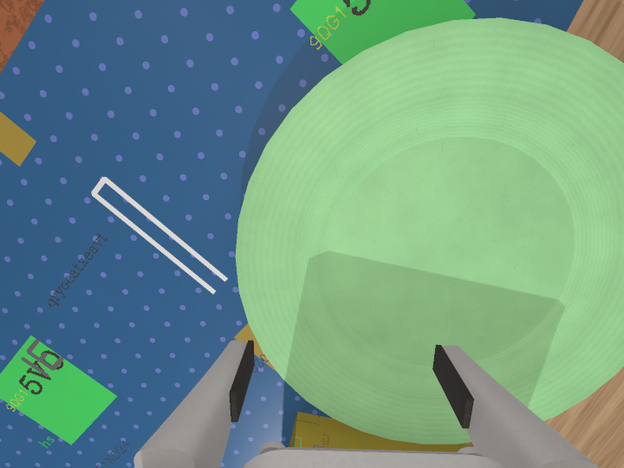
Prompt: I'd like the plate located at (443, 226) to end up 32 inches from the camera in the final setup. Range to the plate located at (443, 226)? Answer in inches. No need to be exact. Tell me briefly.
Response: The z-distance from the camera to the plate located at (443, 226) is 8 inches.

